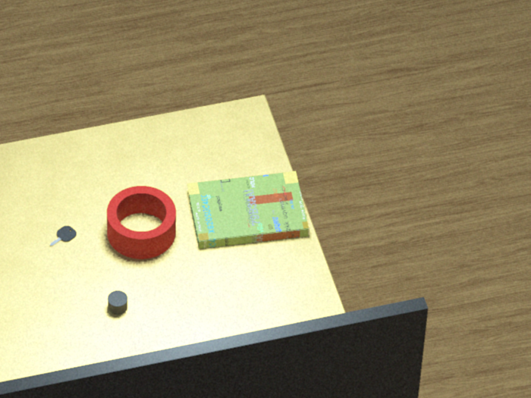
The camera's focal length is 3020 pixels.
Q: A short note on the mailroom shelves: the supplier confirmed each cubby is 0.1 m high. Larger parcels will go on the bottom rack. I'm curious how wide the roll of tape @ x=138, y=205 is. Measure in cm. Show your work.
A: Depth ≈ 457.4 cm
Edges: (107, 222), (175, 222)
Size in the image = 175 - 107 = 68 px
Physical size = depth · size in the image / focal length = 457.4 · 68 / 3020 = 10.3 cm
